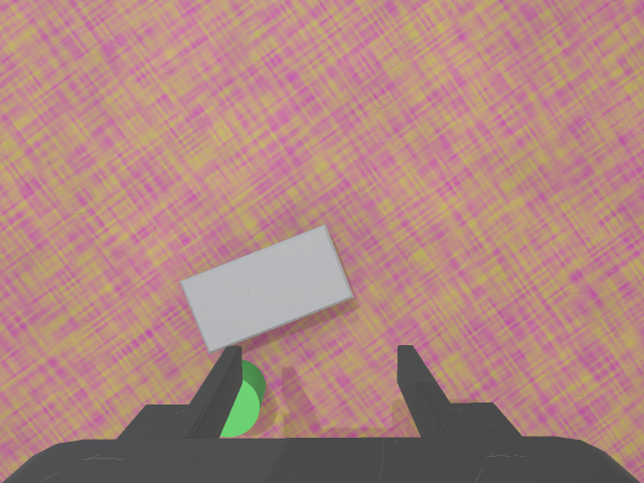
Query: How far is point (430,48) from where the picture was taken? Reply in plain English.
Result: Around 21.8 centimeters.
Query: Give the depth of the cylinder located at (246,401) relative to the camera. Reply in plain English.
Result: The cylinder located at (246,401) sits about 19.8 centimeters away.
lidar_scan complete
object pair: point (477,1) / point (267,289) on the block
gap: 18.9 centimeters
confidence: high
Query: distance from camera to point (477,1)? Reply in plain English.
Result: The depth is 21.8 centimeters.
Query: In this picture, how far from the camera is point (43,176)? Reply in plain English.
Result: 21.7 centimeters.
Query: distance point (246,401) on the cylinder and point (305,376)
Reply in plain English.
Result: It comes to 3.8 centimeters.
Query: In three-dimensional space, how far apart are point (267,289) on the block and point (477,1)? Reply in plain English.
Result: It's 18.9 centimeters.
